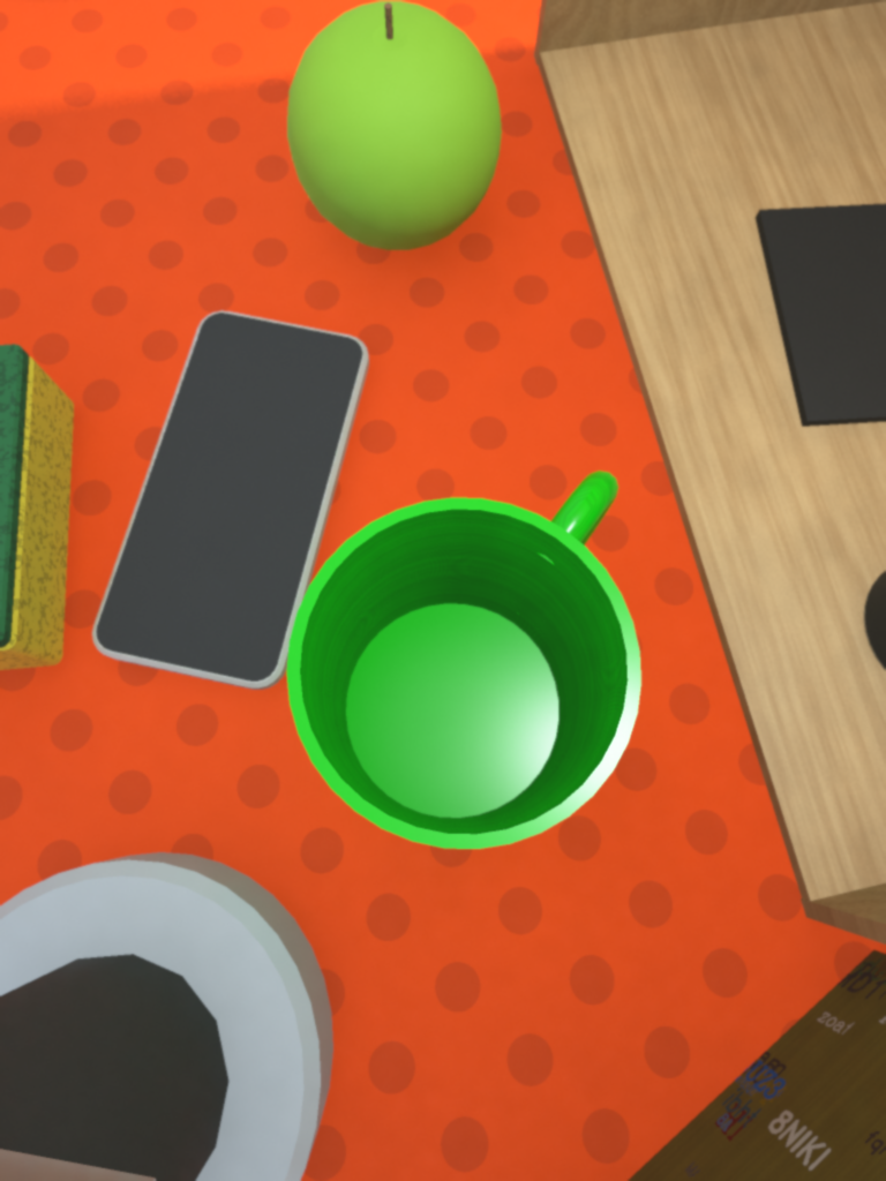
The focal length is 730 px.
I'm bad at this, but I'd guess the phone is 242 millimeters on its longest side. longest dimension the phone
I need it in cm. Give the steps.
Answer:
Depth ~ 27.1 cm
Edge pixels: (182, 673), (278, 322)
Size in pixels = sqrt((278 - 182)**2 + (673 - 322)**2) = 364 px
Real size = depth * size in pixels / focal length = 27.1 * 364 / 730 = 13.5 cm
